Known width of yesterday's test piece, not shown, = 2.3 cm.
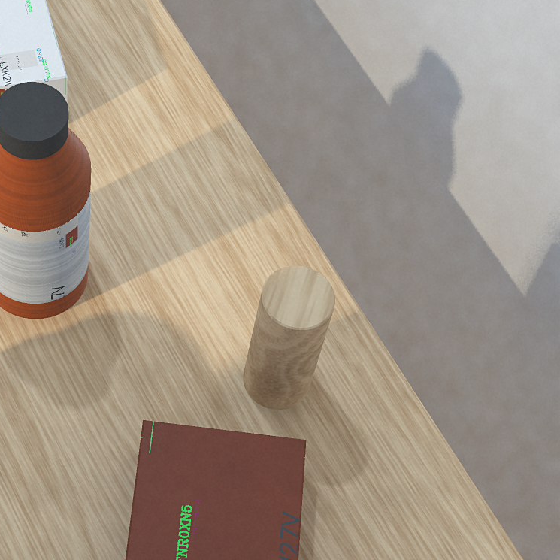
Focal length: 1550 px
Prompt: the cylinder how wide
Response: It measures about 3 cm.

